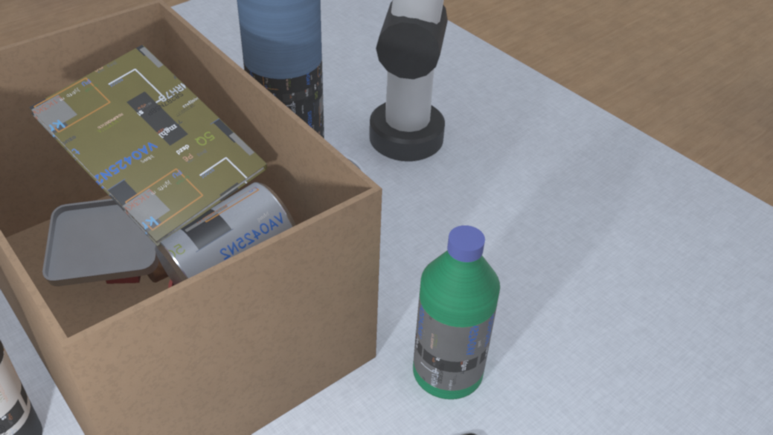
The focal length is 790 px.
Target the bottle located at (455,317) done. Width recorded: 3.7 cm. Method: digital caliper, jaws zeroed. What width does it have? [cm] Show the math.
Actual span = 3.7 cm (given)
Answer: 3.7 cm
